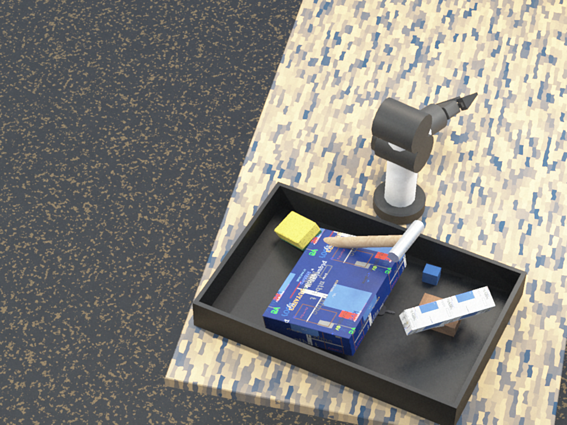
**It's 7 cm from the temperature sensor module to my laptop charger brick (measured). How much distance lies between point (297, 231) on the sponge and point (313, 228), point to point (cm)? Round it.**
around 4 cm

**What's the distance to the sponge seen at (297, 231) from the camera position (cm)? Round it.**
around 332 cm

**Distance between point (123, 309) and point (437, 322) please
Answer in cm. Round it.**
around 147 cm

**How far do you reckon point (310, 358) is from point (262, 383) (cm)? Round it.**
around 11 cm

